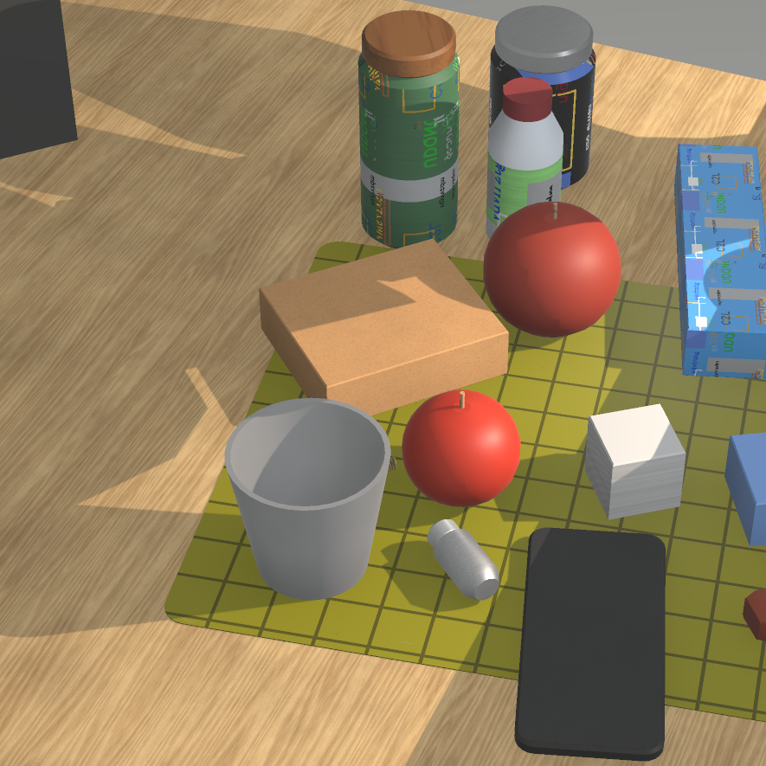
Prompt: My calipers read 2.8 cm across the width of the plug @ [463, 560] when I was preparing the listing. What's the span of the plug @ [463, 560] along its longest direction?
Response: 6.5 cm end to end.

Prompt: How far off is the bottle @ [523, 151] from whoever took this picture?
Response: The camera is 162 cm from the bottle @ [523, 151].

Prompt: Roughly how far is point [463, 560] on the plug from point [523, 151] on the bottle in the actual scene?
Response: I get 38.3 cm.

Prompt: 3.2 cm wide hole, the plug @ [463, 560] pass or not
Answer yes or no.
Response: Yes.

